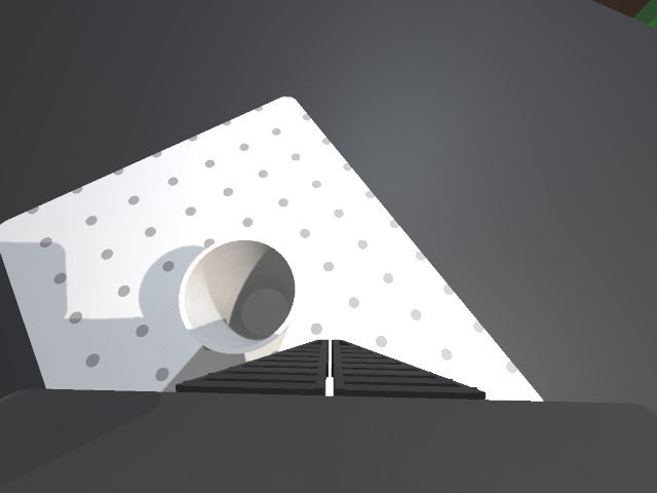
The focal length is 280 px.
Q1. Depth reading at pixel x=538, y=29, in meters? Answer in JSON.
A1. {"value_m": 0.43}

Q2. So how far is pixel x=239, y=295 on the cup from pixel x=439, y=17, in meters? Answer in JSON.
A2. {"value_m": 0.495}

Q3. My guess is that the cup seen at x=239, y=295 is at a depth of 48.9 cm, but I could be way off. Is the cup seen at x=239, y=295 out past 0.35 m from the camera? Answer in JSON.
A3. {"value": false}

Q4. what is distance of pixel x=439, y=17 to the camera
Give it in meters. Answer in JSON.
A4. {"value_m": 0.426}

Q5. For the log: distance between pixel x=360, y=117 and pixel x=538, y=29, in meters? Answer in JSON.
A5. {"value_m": 0.34}

